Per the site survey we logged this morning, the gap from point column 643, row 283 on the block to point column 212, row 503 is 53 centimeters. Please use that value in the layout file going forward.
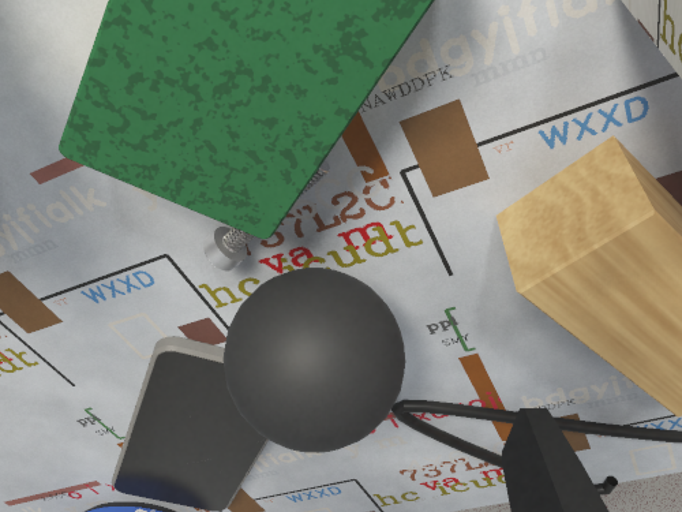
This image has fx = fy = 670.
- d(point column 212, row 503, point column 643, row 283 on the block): 53 centimeters
